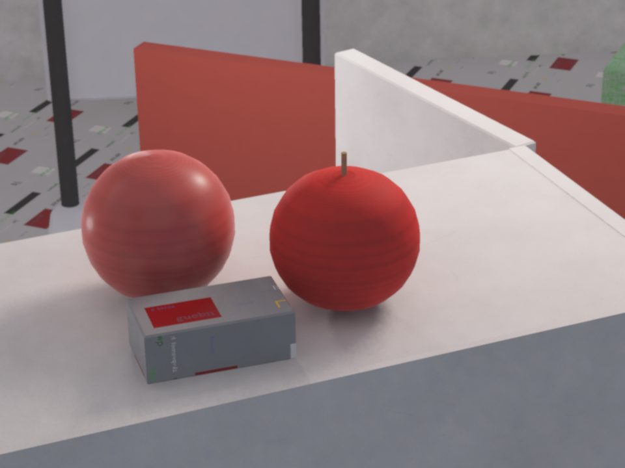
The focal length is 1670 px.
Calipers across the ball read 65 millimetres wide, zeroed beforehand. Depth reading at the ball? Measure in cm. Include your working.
Actual size ≈ 6.5 cm (your figure)
Edges: (81, 233), (232, 209)
Apparent size = √((232 - 81)² + (233 - 209)²) = 153 px
Depth = focal length × actual size / apparent size = 1670 × 6.5 / 153 = 70.9 cm
